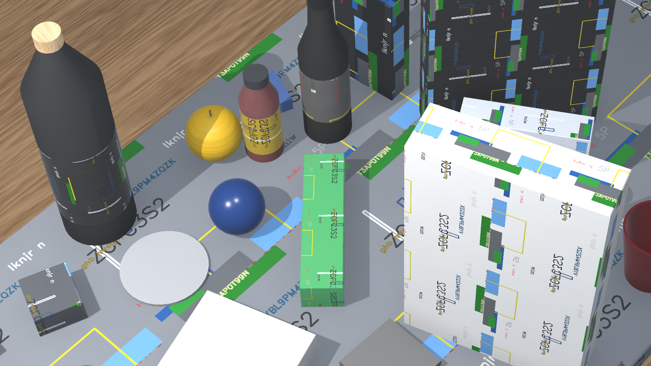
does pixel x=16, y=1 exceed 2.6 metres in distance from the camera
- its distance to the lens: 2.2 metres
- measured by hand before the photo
No.
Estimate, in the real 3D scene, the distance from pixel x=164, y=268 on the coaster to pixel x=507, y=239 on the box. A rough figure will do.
0.4 metres.
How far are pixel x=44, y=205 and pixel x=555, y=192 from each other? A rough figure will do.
1.1 metres.
